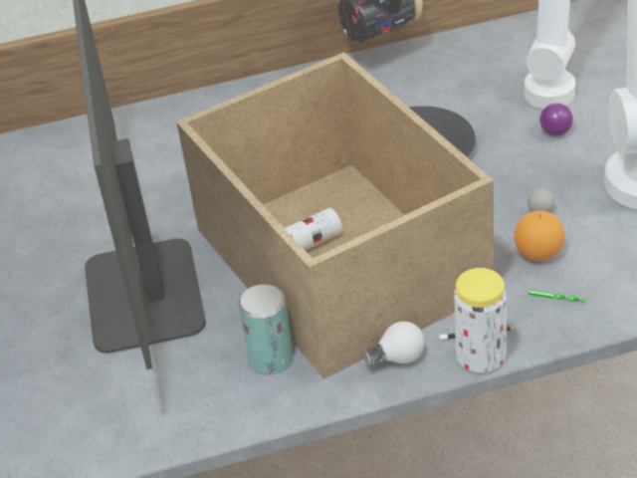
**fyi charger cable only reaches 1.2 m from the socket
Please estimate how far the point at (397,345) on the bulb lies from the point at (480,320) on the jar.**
0.13 m.

